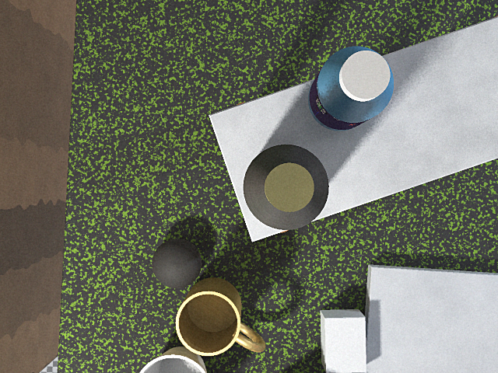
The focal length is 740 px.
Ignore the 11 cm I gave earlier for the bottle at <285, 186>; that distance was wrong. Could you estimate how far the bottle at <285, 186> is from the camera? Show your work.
True size ~ 5.6 cm
Edges: (243, 187), (328, 187)
Size in pixels = 328 - 243 = 85 px
Depth = focal length * true size / size in pixels = 740 * 5.6 / 85 = 48.8 cm
